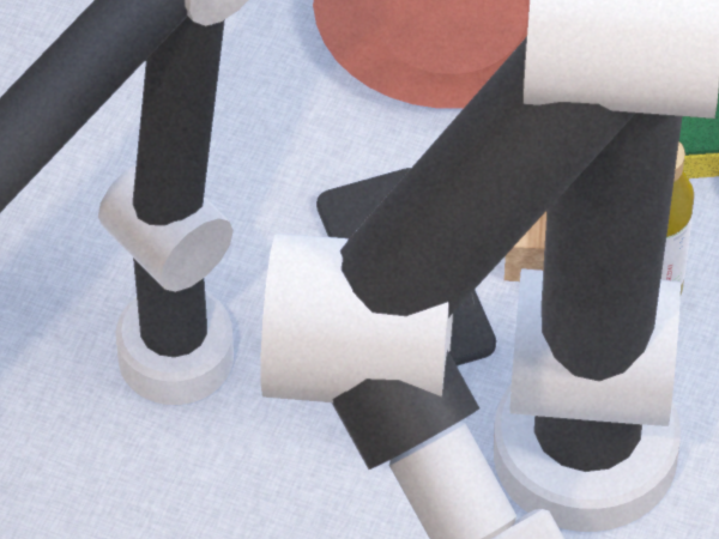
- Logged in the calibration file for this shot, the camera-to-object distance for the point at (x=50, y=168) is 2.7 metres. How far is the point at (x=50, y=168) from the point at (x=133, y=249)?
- 0.26 metres
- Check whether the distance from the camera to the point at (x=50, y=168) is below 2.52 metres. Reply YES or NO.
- NO
